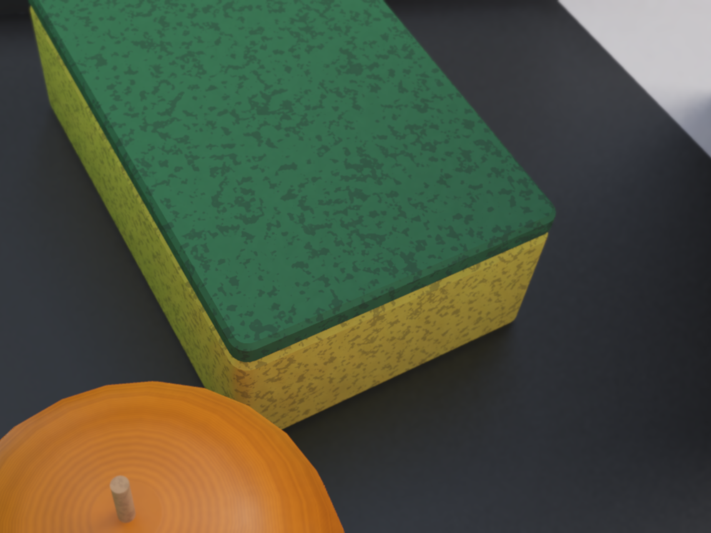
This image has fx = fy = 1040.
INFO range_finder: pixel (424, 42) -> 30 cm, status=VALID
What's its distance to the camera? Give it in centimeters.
30 cm
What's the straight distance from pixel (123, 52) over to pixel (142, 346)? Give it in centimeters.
6.5 cm
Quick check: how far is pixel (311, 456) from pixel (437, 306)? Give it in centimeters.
4.2 cm
